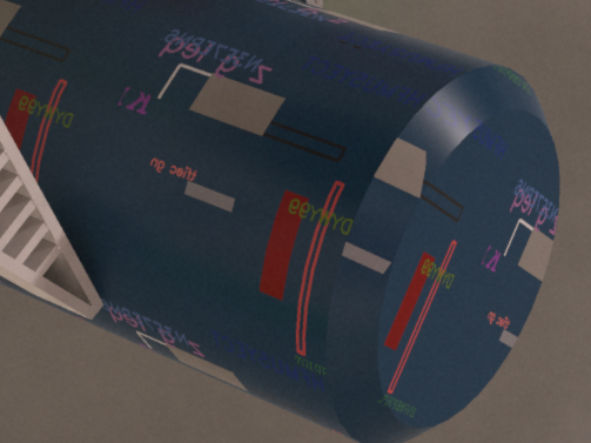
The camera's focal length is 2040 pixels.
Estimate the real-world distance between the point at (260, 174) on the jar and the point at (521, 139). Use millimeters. approximately 47mm
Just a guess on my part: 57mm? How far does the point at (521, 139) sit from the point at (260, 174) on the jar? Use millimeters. approximately 47mm
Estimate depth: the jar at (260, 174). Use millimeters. approximately 333mm
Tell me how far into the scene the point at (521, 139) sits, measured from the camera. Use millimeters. approximately 348mm
